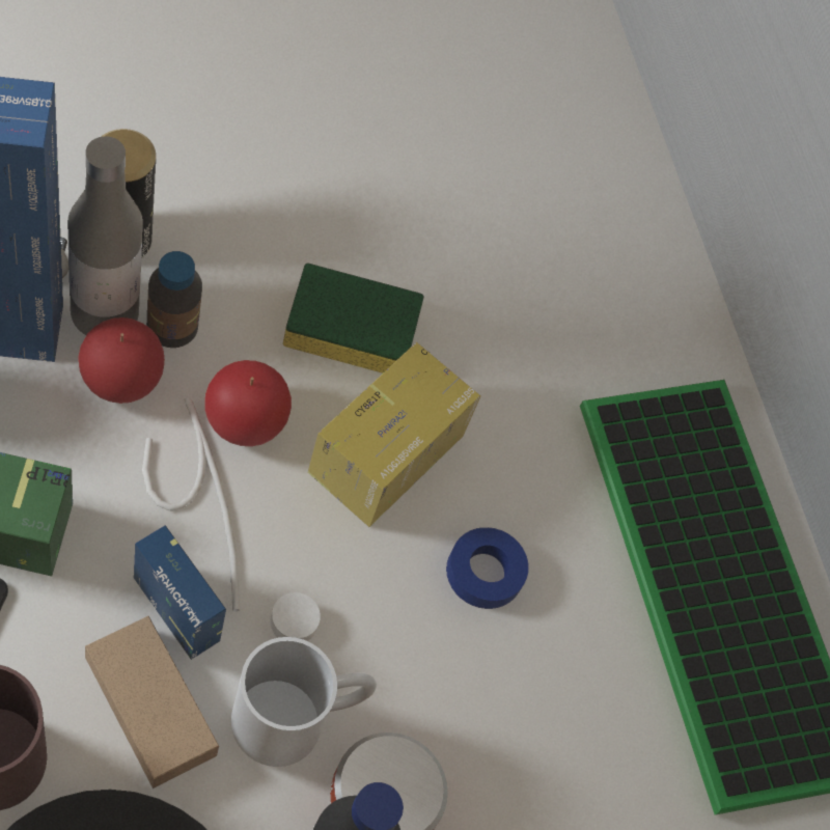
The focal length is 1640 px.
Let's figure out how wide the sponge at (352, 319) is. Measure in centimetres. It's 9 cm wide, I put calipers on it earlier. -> 9 cm
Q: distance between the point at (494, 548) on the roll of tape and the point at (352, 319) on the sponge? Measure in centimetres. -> Approx. 20 cm
